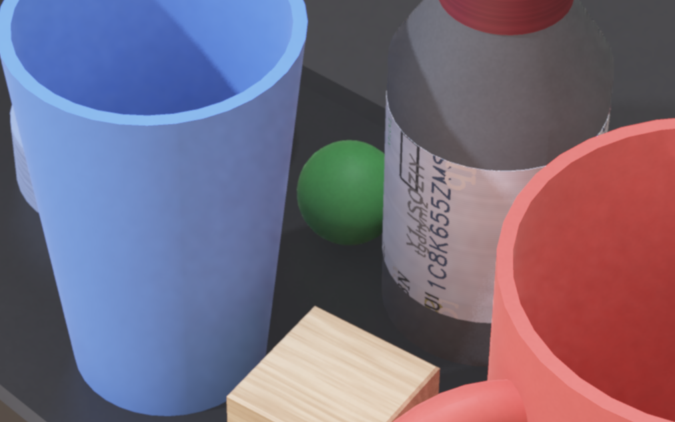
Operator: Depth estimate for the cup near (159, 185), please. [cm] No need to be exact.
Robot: ~51 centimeters
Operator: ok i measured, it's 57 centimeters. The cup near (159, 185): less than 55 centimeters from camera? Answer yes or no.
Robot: No
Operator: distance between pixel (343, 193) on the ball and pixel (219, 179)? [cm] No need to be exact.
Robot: ~9 centimeters
